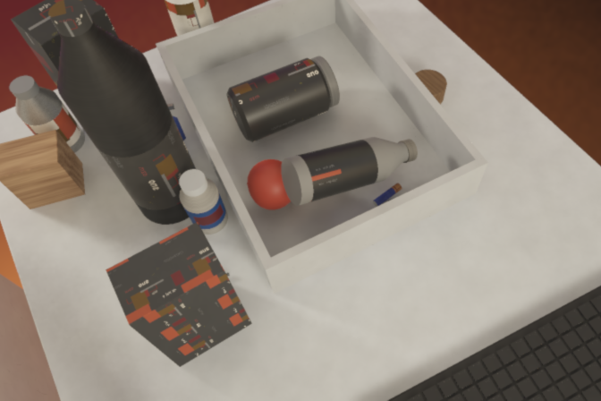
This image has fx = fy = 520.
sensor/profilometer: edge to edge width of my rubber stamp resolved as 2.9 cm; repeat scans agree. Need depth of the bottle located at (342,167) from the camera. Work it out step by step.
Physical span ≈ 5.7 cm
Endpoints: (344, 143), (355, 188)
Span in the image = √((355 − 344)² + (188 − 143)²) = 46 px
Distance = focal length × physical span / span in the image = 520 × 5.7 / 46 = 64.4 cm
